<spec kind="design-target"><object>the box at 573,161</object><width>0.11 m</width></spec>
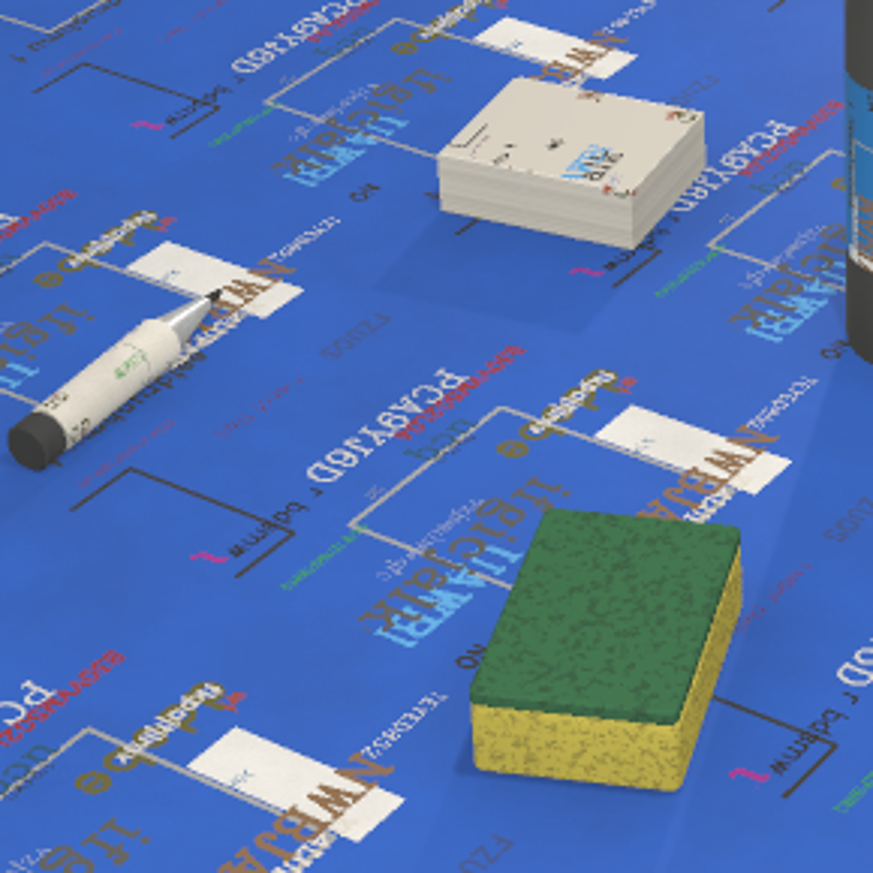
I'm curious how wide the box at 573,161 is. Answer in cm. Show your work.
Distance: about 149.3 cm
Endpoints: (456, 138), (686, 184)
Span in pixels = sqrt((686 - 456)^2 + (184 - 138)^2) = 235 px
Focal length: about 3760 px
True span = distance * span in pixels / focal length = 149.3 * 235 / 3760 = 9.3 cm
